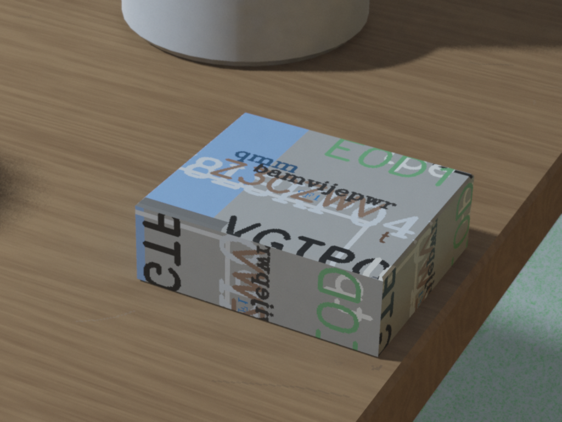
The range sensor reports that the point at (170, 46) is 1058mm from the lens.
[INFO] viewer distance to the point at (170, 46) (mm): 1058
